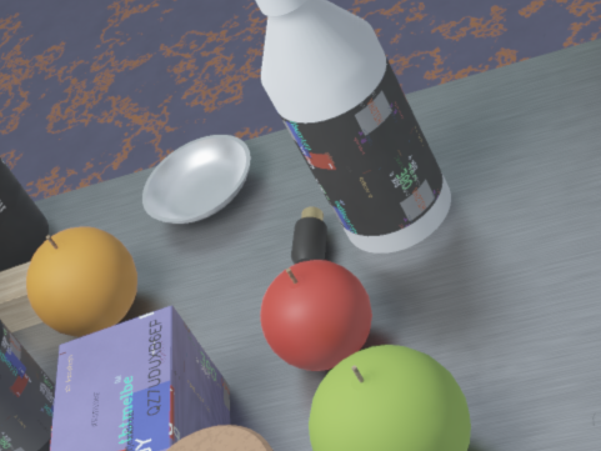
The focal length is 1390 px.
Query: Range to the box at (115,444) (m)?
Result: 0.691 m
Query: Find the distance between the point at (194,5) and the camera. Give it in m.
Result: 2.859 m
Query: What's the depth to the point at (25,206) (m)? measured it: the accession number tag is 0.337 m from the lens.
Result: 0.948 m
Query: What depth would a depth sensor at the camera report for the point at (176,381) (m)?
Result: 0.713 m
